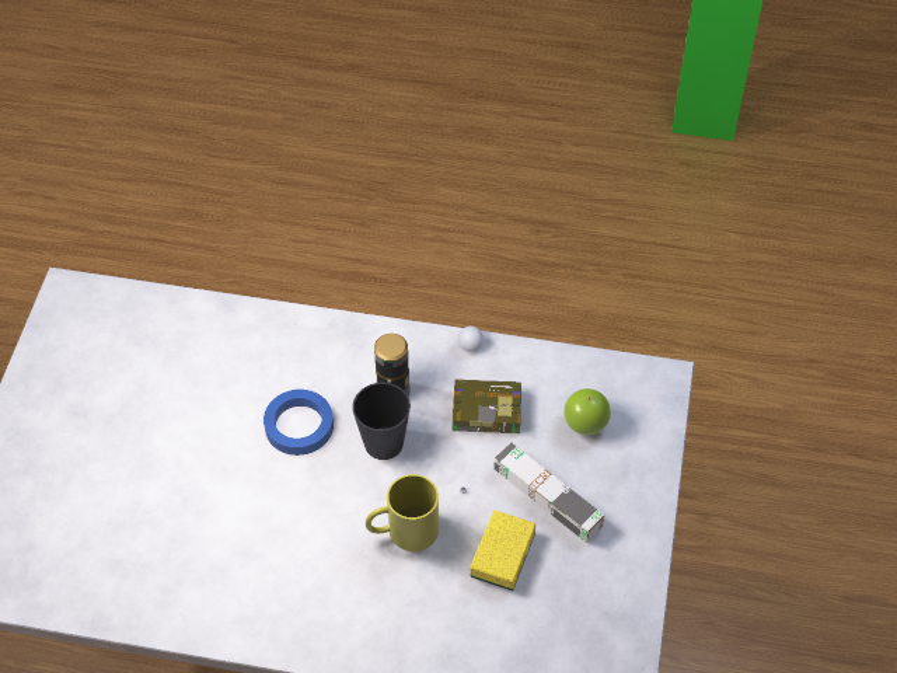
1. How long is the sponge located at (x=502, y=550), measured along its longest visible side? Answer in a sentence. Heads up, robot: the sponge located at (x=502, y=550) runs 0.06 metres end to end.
Along its longest axis, the sponge located at (x=502, y=550) measures 0.06 metres.
